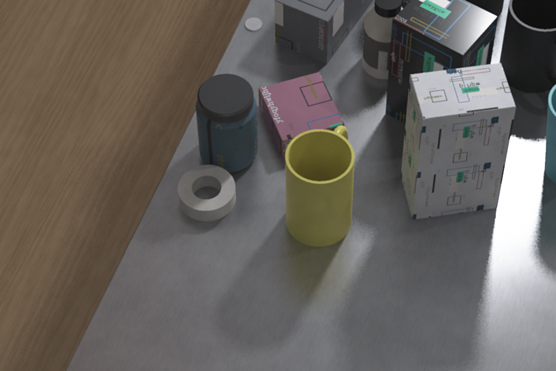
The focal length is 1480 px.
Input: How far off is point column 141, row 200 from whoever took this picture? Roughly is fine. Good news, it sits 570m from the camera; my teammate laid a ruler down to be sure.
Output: 570m can't be right. It looks like about 2.5m.
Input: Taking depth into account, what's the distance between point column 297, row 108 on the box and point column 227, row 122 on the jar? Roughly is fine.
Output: Approx. 0.1m.
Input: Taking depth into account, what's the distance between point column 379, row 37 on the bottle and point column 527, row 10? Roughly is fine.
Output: Approx. 0.2m.
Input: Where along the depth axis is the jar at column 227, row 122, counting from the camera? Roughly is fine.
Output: Approx. 1.5m.
